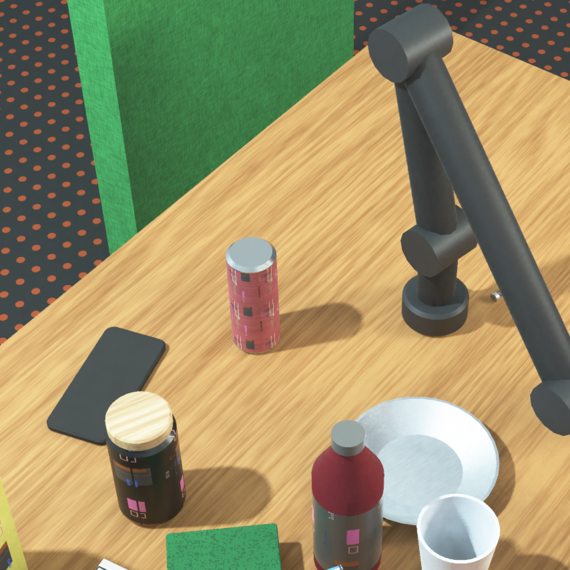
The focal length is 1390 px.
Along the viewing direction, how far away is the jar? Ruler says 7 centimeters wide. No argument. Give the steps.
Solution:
Physical size ≈ 7.0 cm (your figure)
Edge pixels: (110, 465), (179, 451)
Apparent size = √((179 - 110)² + (465 - 451)²) = 70 px
Depth = focal length · physical size / apparent size = 1390 · 7.0 / 70 = 139.0 cm
